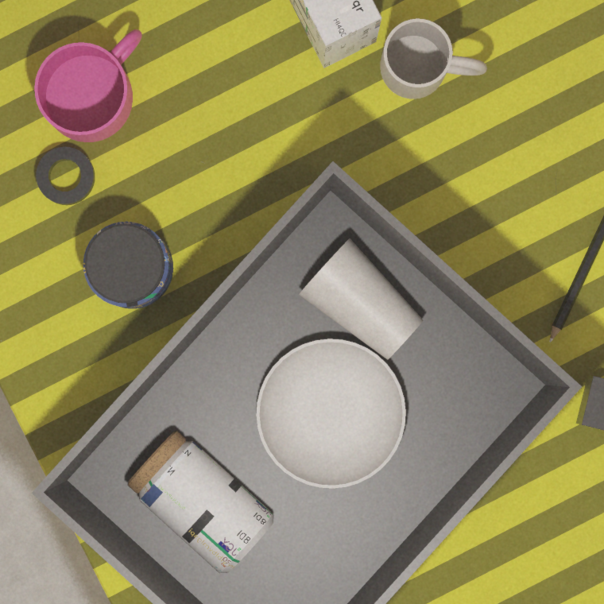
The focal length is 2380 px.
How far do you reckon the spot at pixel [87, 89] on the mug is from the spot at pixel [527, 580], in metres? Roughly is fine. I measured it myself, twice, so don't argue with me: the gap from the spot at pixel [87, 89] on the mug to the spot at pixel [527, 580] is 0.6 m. 0.6 m
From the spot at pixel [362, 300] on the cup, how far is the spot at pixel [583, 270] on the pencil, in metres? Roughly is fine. 0.2 m
